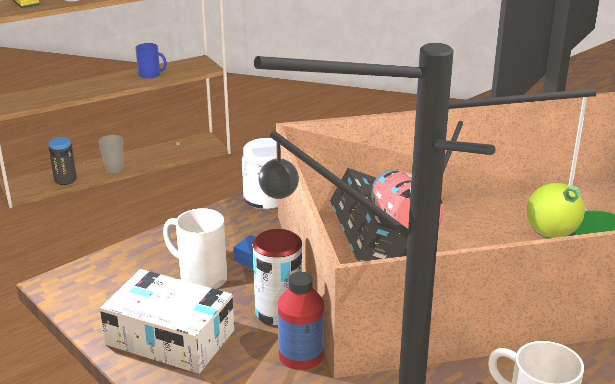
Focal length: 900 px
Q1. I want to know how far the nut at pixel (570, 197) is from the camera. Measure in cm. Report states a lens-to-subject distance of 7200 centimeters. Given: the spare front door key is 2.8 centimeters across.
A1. Roughly 81.3 centimeters. The 7200 centimeters figure must have the wrong number or unit.

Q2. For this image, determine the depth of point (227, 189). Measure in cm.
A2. 295.8 centimeters.

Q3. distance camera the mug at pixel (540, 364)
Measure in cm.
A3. 108.9 centimeters.

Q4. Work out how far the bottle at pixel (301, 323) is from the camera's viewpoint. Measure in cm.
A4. 111.4 centimeters.

